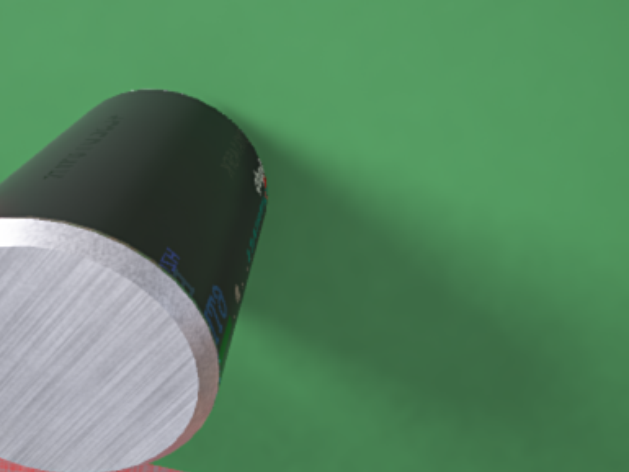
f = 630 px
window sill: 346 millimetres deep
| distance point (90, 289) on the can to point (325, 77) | 121 millimetres. |
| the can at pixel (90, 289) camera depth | 137 millimetres. |
